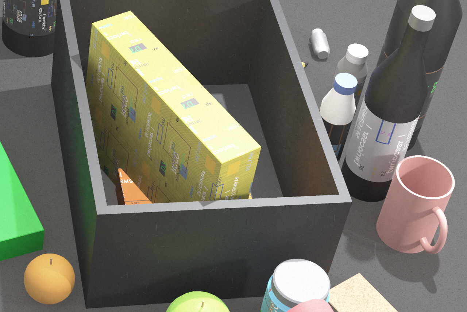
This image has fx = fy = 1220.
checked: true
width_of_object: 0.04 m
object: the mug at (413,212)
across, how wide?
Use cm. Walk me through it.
True size = 4.0 cm (your figure)
There's nothing to calculate: the width is 4.0 cm.
